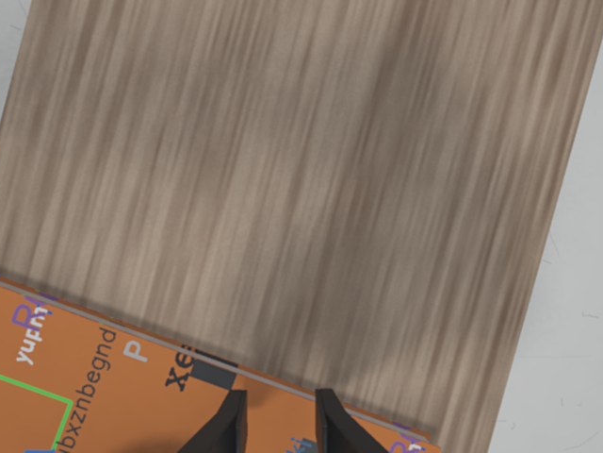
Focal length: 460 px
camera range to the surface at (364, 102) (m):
0.17
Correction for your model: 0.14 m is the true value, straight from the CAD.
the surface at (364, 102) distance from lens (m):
0.14
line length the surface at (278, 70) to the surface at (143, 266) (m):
0.07
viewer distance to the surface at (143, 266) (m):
0.14
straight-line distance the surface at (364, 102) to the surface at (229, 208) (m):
0.05
